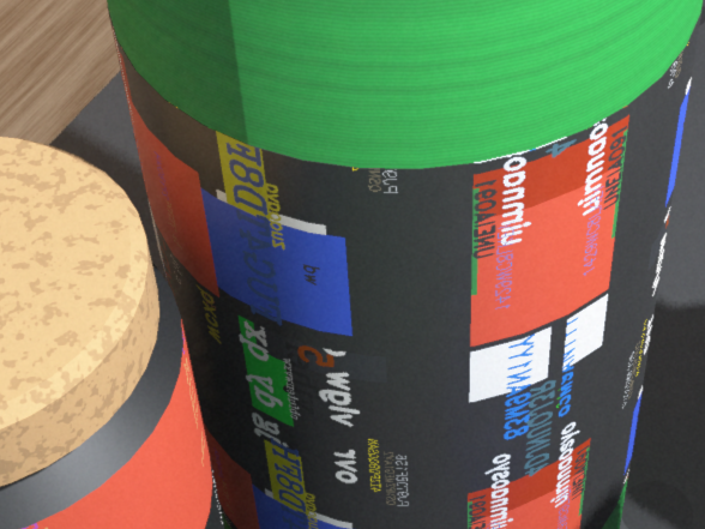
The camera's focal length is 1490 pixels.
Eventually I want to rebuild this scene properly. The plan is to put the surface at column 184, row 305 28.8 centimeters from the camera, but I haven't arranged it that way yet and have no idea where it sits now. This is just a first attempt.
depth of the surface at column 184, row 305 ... 24.4 centimeters
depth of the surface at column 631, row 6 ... 18.5 centimeters
